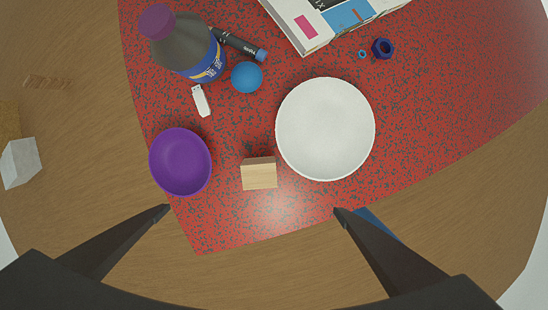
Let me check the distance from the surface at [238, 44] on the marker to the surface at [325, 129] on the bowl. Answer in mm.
approx. 173 mm
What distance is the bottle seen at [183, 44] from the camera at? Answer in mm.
approx. 156 mm
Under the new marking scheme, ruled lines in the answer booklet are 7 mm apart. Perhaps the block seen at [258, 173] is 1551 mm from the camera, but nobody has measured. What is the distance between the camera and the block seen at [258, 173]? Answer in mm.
approx. 263 mm
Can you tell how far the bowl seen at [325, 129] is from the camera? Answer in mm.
approx. 299 mm
